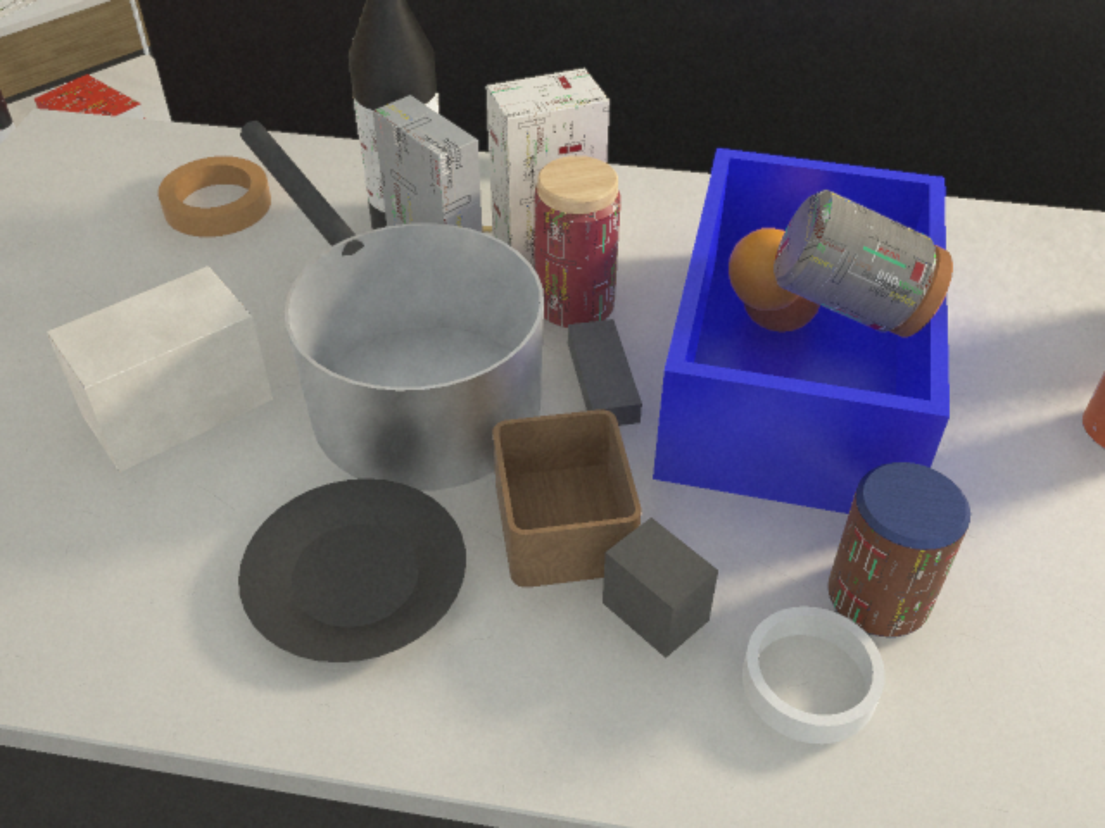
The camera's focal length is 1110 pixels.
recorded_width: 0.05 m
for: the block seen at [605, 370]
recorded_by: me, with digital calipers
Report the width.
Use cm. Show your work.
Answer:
Physical span = 5.0 cm (as stated)
Answer: 5.0 cm
